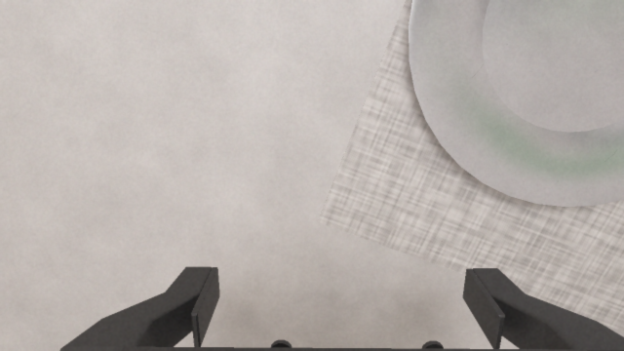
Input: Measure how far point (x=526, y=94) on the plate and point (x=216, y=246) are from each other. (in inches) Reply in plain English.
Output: Around 8.8 inches, point to point.
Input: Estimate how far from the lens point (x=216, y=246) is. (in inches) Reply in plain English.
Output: Somewhere near 11.3 inches.
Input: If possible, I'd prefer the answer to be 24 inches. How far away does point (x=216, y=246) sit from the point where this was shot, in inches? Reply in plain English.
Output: Roughly 11.3 inches from the viewpoint.
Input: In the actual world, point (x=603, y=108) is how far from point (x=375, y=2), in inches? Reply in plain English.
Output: I'd say 6 inches.
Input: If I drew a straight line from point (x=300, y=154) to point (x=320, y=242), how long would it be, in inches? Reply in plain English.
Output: Roughly 2.5 inches in a straight line.
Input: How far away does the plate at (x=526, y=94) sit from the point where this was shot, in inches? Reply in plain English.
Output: That's 9.7 inches.
